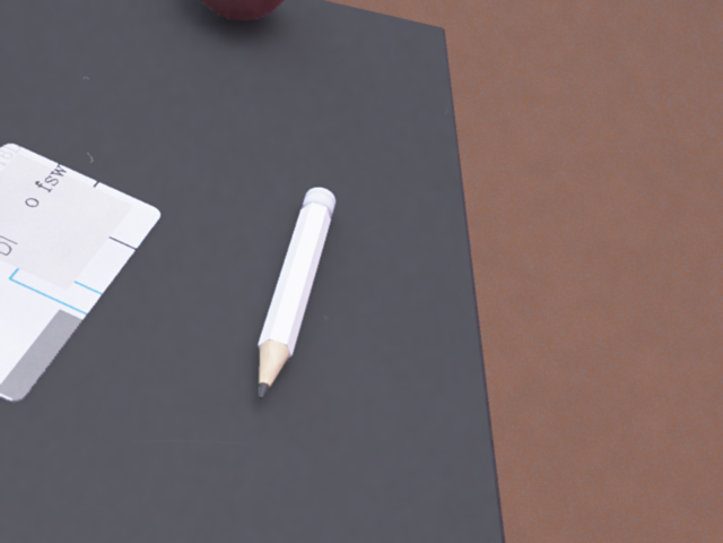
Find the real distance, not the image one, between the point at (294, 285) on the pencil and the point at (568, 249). They're about 1315 millimeters apart.
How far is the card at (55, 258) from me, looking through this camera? Estimated at 338 millimeters.
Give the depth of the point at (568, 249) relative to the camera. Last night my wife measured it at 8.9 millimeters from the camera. Roughly 1623 millimeters. The 8.9 millimeters figure must have the wrong number or unit.
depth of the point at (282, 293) I'd say 342 millimeters.
